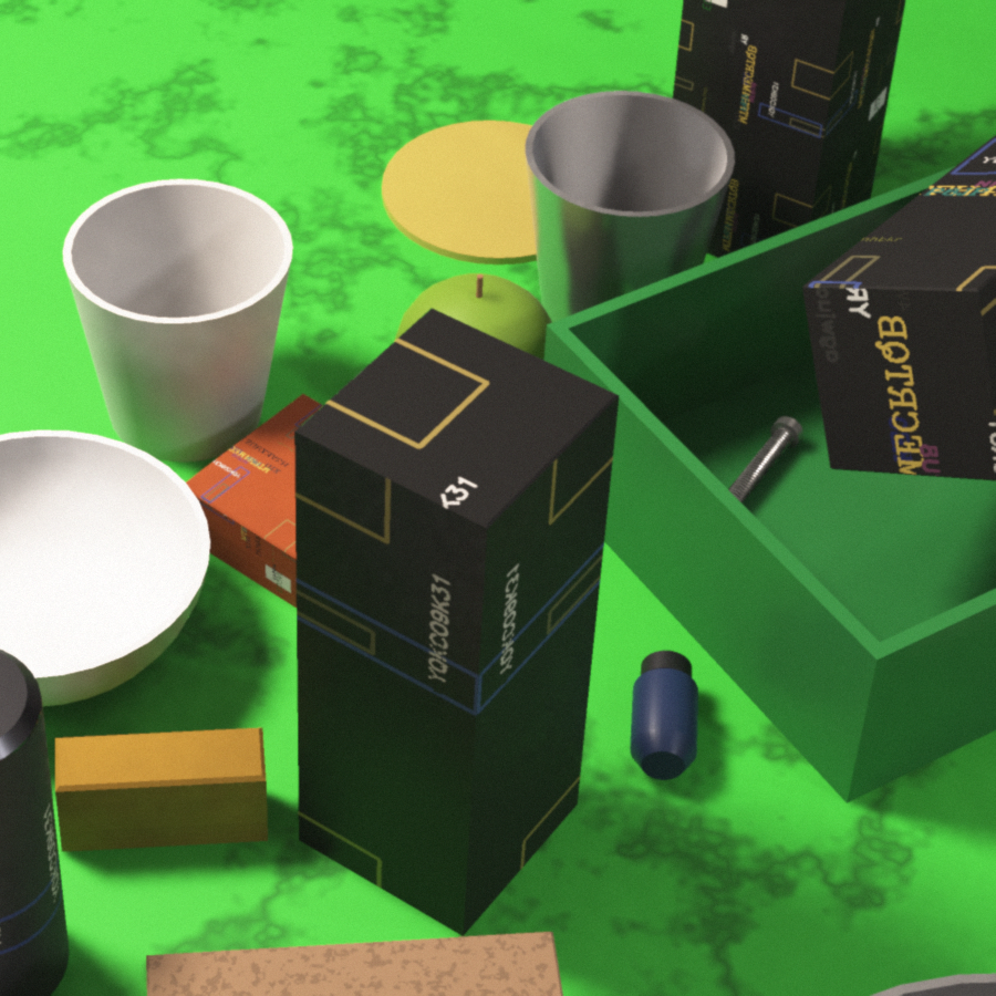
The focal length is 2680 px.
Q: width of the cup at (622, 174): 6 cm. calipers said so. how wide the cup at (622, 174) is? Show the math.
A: Real size ≈ 6.0 cm (as stated)
No estimate is needed, so the answer is 6.0 cm.
